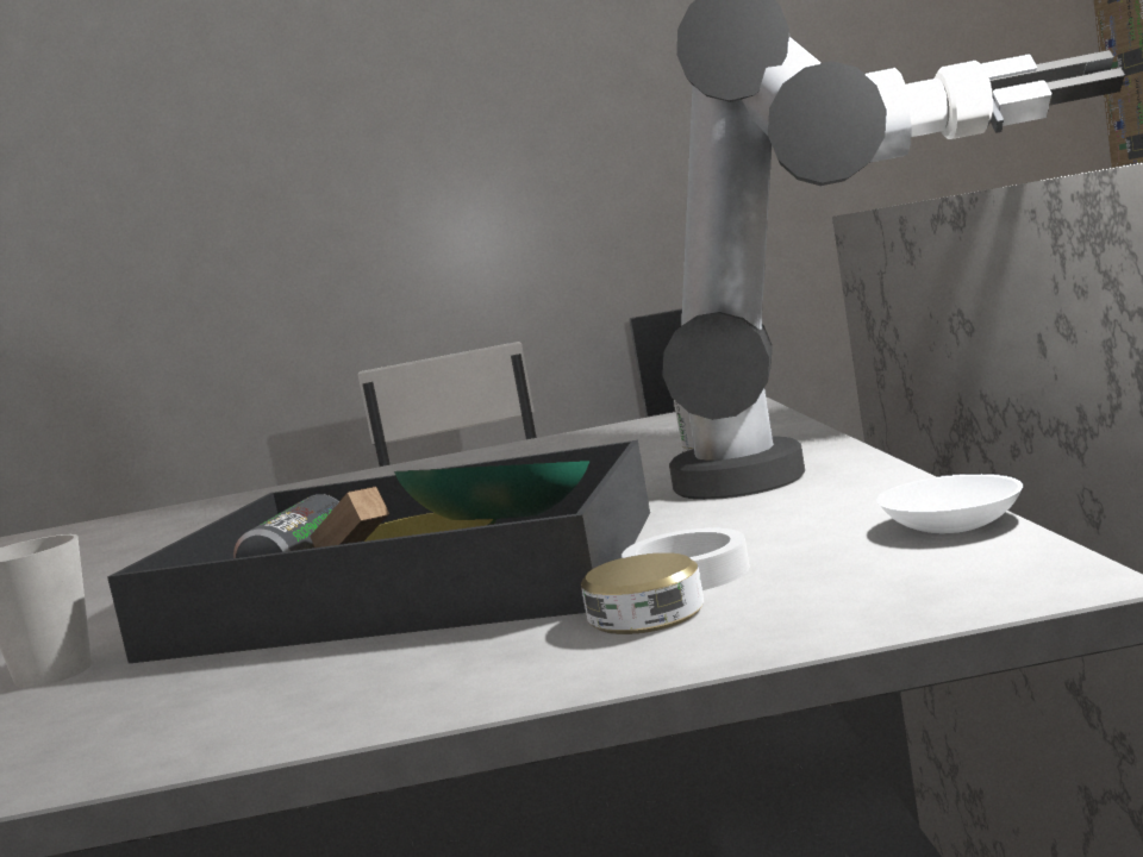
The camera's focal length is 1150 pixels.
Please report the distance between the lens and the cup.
92 cm.

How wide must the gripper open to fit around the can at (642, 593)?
8.2 cm.

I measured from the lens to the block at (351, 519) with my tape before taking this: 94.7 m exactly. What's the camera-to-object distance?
That 94.7 m doesn't fit this picture. I'd estimate 94.7 cm.

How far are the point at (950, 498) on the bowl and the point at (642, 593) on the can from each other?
32.3 cm.

